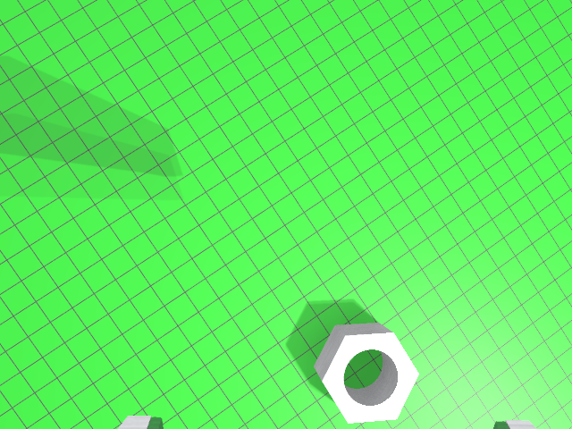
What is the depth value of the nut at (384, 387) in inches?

8.1 inches

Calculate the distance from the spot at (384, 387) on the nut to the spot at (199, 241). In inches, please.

4.3 inches

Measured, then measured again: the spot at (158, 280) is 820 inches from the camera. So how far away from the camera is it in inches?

That 820 inches doesn't fit this picture. I'd estimate 8.1 inches.

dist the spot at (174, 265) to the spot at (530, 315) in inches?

7.1 inches

